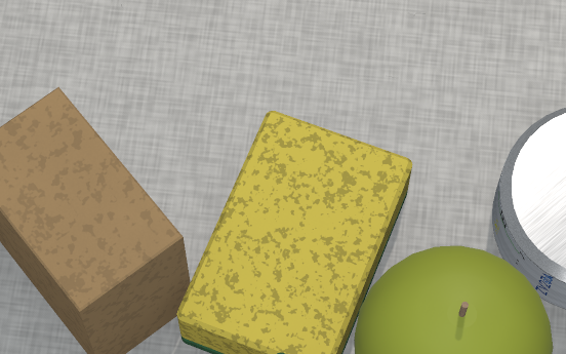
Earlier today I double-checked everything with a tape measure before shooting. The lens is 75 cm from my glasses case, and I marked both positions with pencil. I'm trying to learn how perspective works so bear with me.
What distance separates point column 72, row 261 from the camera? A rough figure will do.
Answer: 58 cm.
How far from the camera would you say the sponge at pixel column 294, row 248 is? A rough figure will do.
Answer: 63 cm.
